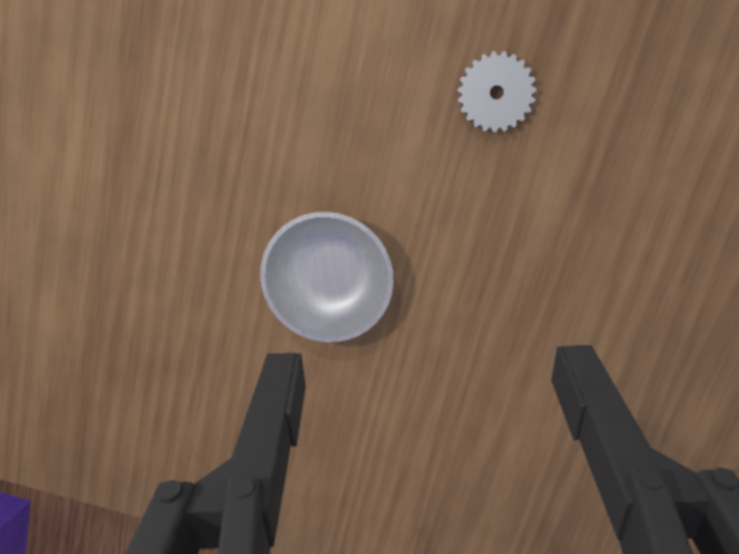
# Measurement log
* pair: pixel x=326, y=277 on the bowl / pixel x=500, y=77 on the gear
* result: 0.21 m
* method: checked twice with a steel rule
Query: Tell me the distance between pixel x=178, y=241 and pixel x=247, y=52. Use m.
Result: 0.168 m
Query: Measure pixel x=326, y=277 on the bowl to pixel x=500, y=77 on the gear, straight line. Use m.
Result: I get 0.21 m.
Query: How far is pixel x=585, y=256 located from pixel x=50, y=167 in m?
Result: It comes to 0.457 m.
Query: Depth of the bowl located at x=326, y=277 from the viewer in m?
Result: That's 0.485 m.
